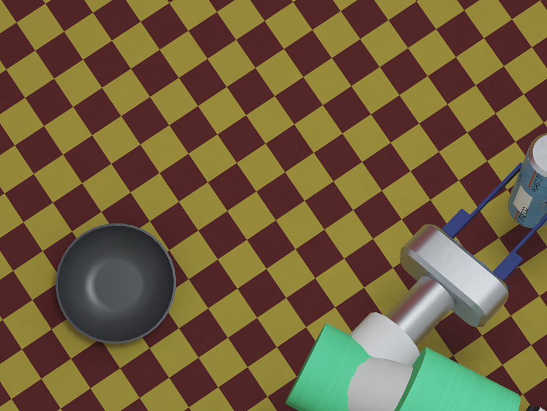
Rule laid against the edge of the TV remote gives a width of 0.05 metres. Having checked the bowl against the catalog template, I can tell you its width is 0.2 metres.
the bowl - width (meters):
0.2
